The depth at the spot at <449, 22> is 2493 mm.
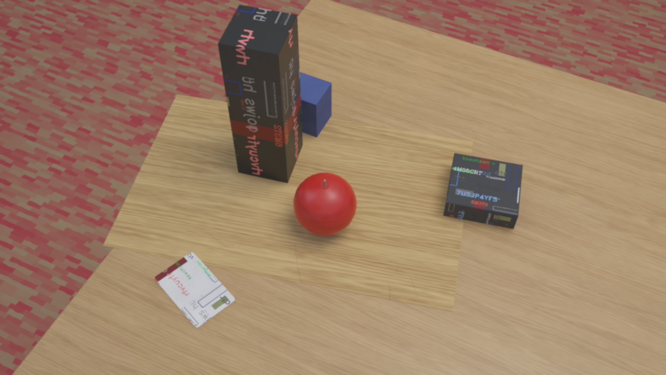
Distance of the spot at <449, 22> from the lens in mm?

2493 mm

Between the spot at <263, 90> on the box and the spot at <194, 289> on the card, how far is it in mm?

around 239 mm

